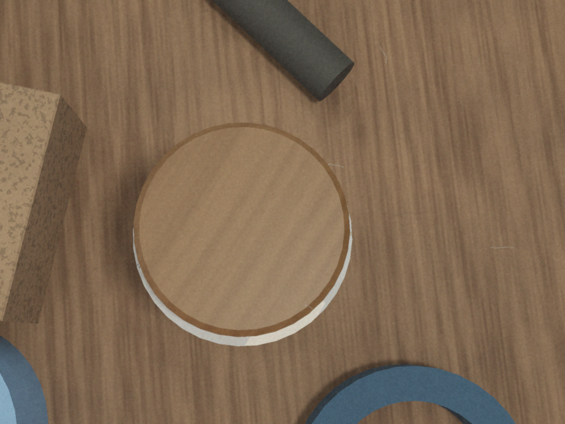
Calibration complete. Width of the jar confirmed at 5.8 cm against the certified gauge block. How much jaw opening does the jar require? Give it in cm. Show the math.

True span = 5.8 cm (your figure)
There's nothing to calculate: the width is 5.8 cm.
